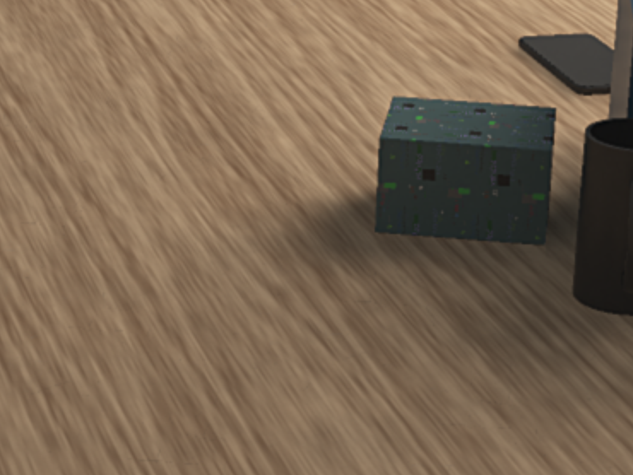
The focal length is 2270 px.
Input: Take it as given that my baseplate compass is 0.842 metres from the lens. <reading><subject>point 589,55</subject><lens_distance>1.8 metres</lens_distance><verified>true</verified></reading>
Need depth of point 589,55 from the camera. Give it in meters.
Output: 1.8 m
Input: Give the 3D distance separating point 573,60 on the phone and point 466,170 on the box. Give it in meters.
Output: Around 0.39 m
